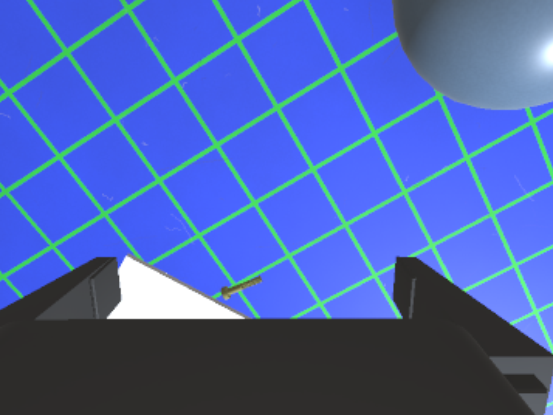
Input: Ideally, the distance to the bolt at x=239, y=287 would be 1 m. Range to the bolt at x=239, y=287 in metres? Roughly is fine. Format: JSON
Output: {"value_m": 0.18}
